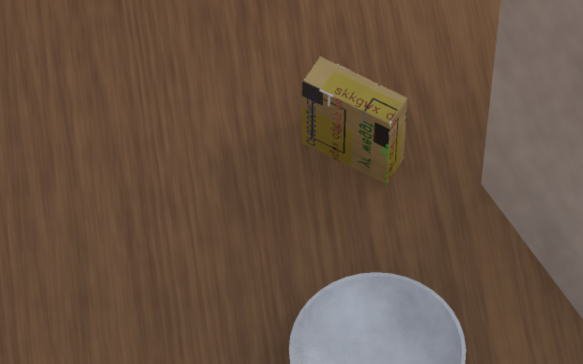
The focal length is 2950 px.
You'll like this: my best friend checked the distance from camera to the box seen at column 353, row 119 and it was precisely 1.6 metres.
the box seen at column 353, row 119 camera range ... 1.6 metres
